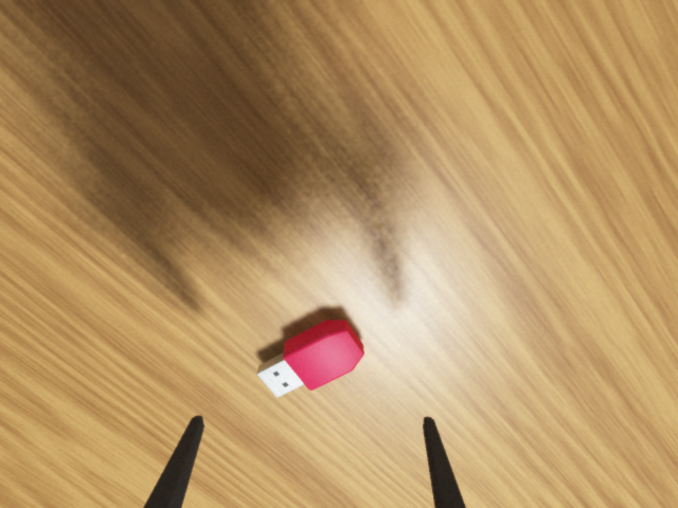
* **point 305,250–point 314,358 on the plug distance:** 0.035 m
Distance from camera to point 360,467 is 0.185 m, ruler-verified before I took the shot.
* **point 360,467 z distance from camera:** 0.185 m
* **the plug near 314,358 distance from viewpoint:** 0.151 m
